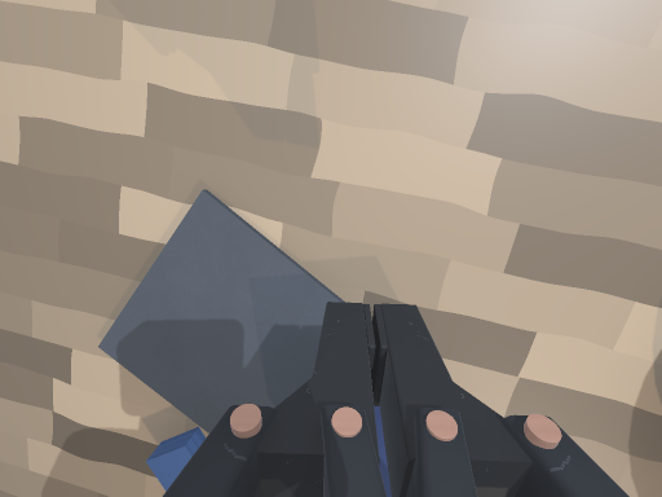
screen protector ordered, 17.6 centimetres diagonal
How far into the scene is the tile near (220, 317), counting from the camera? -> Approximately 14.2 centimetres.
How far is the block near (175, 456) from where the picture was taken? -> Approximately 15 centimetres.
